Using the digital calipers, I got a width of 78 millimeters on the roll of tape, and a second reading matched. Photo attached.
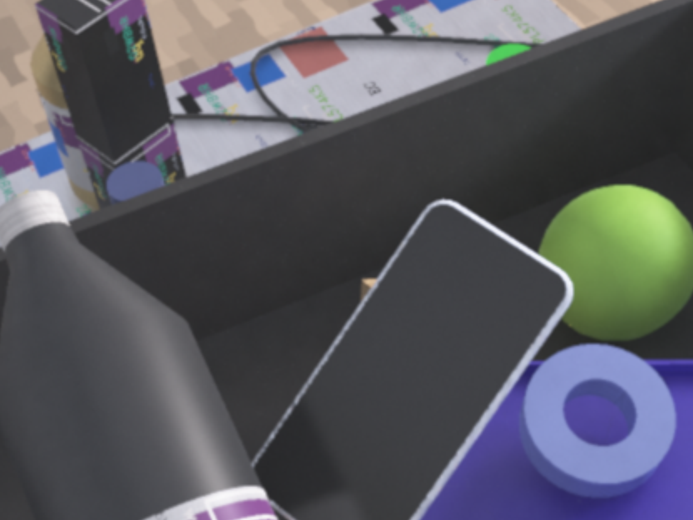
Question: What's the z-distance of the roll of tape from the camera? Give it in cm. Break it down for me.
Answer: Physical span ≈ 7.8 cm (from the question)
Edge pixels: (527, 386), (663, 454)
Apparent span = √((663 - 527)² + (454 - 386)²) = 152 px
Focal length ≈ 1320 px
Distance from the camera = focal length · physical span / apparent span = 1320 · 7.8 / 152 = 67.7 cm
